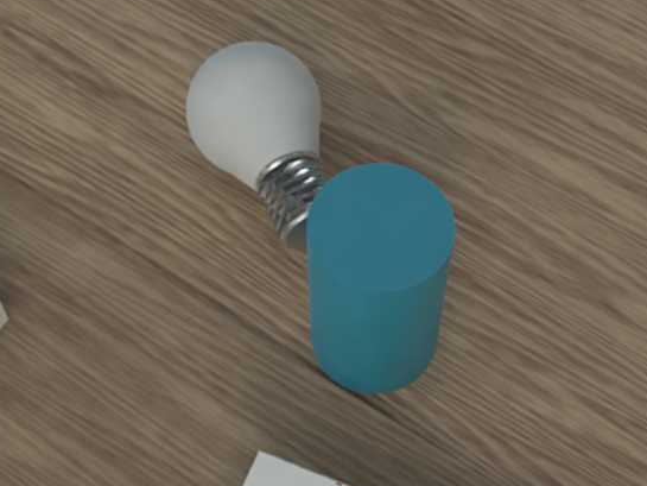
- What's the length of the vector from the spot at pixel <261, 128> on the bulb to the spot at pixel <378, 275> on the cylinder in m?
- Roughly 0.095 m.
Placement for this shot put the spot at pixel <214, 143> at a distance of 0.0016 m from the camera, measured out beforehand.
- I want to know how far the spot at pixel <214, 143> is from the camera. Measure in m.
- 0.0016 m can't be right. It looks like about 0.475 m.
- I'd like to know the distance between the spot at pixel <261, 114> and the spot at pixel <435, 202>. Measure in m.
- Roughly 0.088 m.
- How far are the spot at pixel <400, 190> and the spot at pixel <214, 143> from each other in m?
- Roughly 0.093 m.
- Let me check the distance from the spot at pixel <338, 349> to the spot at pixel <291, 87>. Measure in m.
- Roughly 0.099 m.
